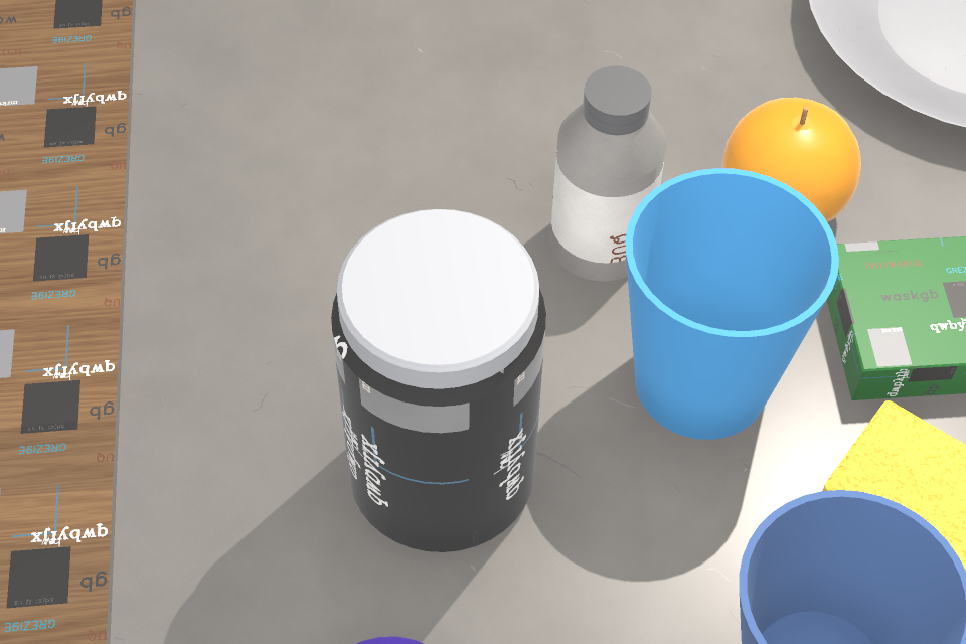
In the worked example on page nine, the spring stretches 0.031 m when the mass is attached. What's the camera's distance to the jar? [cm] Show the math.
Real size ≈ 7.9 cm
Edge pixels: (338, 380), (540, 380)
Size in the image = 540 − 338 = 202 px
Focal length ≈ 1580 px
Depth = focal length × real size / size in the image = 1580 × 7.9 / 202 = 61.8 cm
